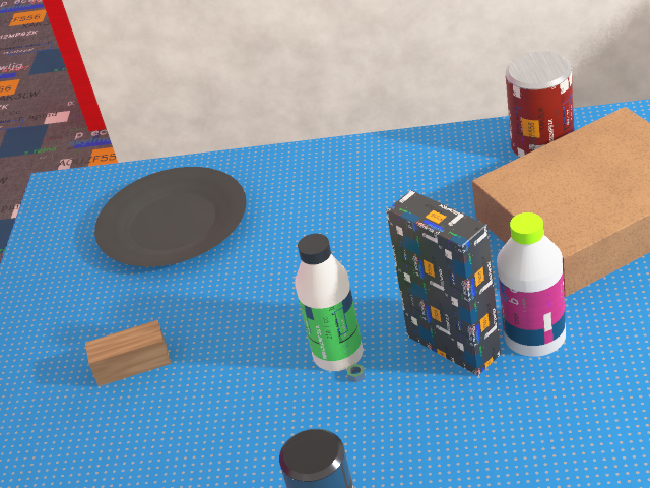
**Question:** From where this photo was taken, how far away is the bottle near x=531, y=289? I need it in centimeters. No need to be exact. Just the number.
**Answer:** 112

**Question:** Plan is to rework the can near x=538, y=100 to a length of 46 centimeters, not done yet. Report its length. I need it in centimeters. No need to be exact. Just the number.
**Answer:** 11

